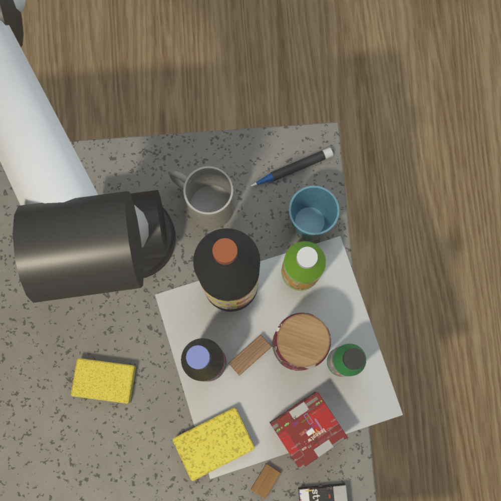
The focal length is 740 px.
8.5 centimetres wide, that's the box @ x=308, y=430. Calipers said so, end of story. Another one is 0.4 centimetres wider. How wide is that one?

8.9 centimetres

